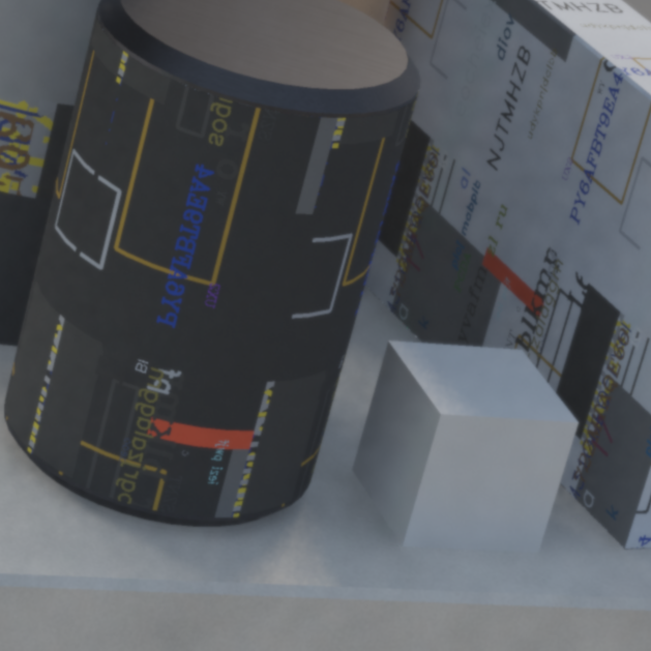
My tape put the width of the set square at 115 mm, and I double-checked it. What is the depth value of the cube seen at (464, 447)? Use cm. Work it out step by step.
True size ≈ 4.9 cm
Endpoints: (365, 420), (561, 476)
Size in the image = sqrt((561 - 365)^2 + (476 - 420)^2) = 204 px
Focal length ≈ 3610 px
Depth = focal length * true size / size in the image = 3610 * 4.9 / 204 = 86.7 cm
